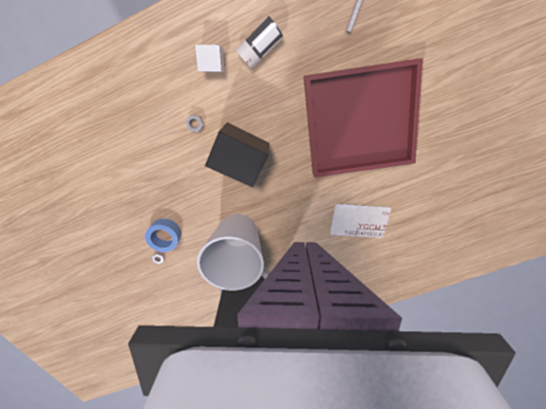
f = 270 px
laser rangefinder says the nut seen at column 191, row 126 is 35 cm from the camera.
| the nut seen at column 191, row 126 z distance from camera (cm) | 35 |
